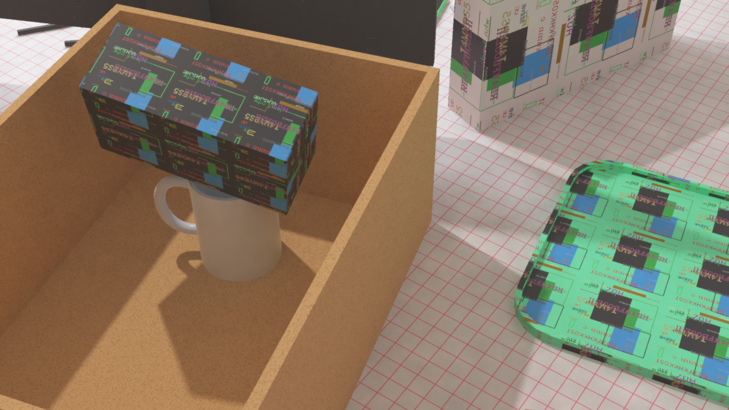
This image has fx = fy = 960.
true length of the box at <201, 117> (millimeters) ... 183
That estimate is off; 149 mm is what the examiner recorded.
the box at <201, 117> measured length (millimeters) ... 149
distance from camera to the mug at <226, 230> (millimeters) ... 644
